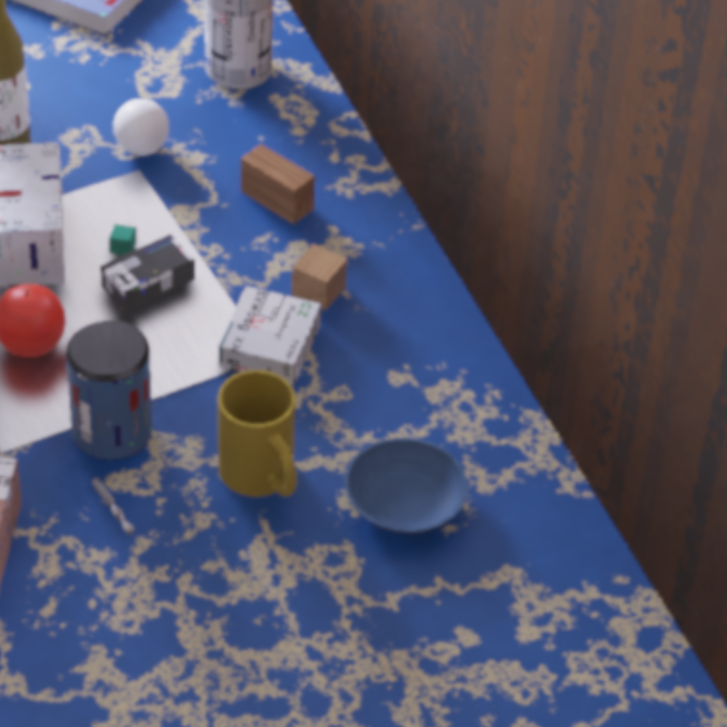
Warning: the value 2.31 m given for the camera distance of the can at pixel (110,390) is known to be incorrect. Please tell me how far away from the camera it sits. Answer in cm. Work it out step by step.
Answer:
True span ≈ 12.5 cm
Edge pixels: (107, 321), (111, 459)
Span in pixels = √((111 - 107)² + (459 - 321)²) = 138 px
Focal length ≈ 2280 px
Distance = focal length × true span / span in pixels = 2280 × 12.5 / 138 = 206.5 cm
